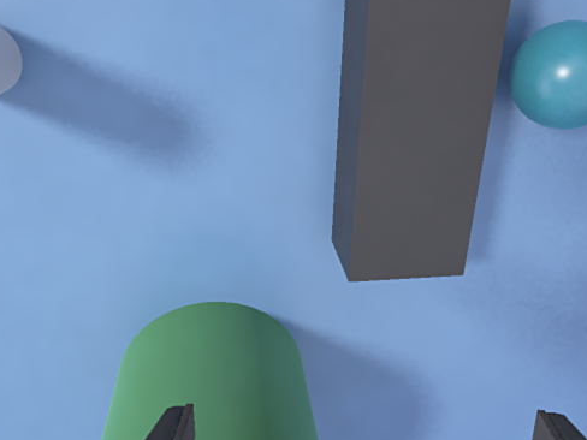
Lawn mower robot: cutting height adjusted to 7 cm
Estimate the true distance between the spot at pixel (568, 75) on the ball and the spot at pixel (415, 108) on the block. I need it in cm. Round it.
about 6 cm

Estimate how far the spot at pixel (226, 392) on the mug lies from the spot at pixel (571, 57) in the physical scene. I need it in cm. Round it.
about 18 cm

